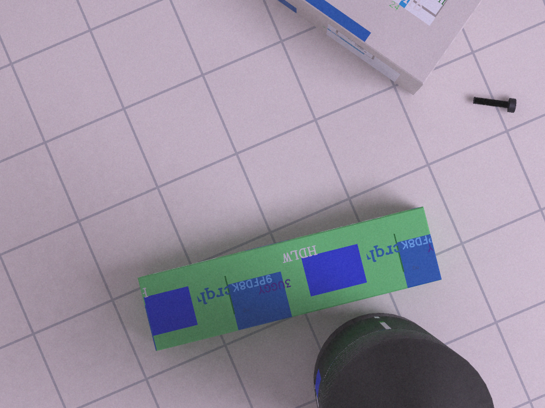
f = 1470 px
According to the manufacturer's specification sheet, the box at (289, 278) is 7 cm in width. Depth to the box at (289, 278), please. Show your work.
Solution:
True size ≈ 7.0 cm (as stated)
Edges: (280, 242), (298, 314)
Size in the image = sqrt((298 - 280)^2 + (314 - 242)^2) = 74 px
Distance = focal length * true size / size in the image = 1470 * 7.0 / 74 = 139.1 cm
